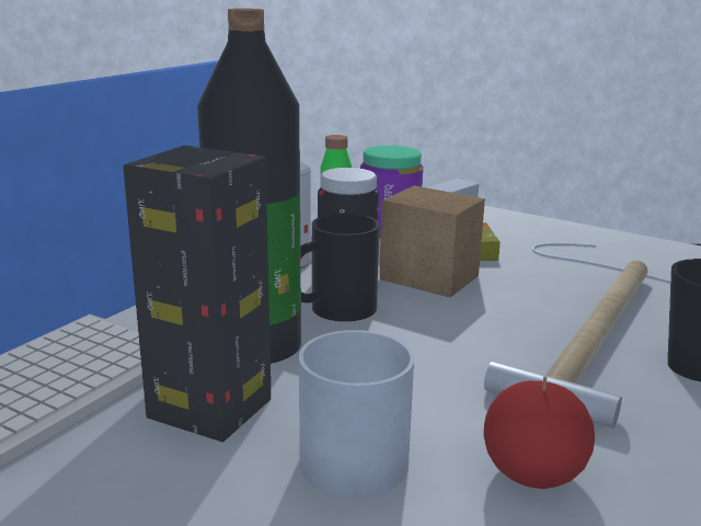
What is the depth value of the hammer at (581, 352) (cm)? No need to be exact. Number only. 71
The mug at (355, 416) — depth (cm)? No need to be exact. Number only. 52
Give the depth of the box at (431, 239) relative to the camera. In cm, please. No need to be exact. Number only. 86
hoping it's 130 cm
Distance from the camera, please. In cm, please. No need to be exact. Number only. 86
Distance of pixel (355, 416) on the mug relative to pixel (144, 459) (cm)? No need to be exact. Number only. 18
